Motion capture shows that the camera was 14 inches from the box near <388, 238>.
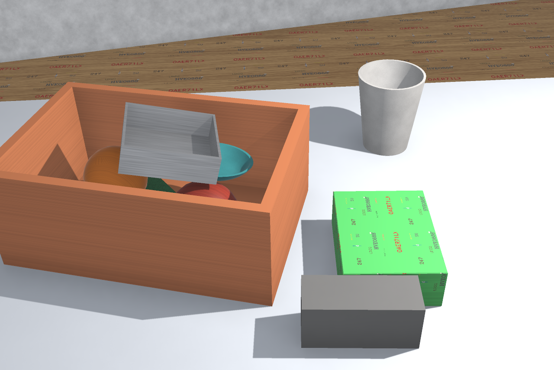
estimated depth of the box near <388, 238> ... 14 inches
